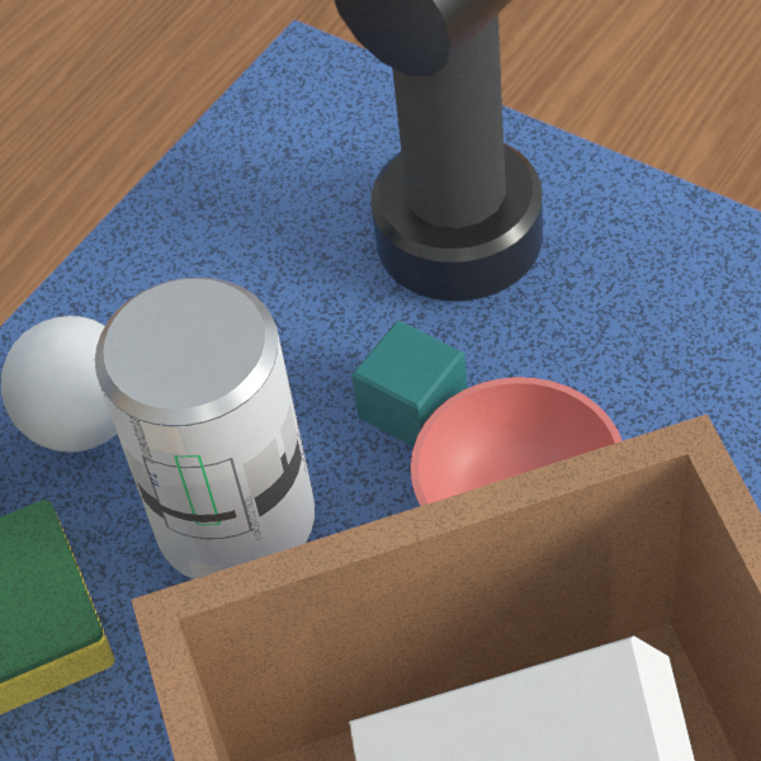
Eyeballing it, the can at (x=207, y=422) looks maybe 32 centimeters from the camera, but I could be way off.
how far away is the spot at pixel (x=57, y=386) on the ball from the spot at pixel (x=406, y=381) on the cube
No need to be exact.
Approximately 14 centimeters.
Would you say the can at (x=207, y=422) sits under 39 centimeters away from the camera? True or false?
False
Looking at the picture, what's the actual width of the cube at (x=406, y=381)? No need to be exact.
I'd estimate 4 centimeters.
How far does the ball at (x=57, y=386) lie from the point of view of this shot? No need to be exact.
I'd say 71 centimeters.
